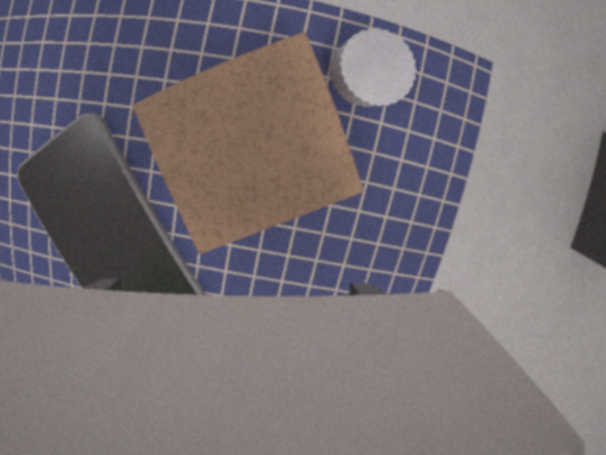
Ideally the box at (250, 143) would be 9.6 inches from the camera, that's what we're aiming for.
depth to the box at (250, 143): 5.9 inches.
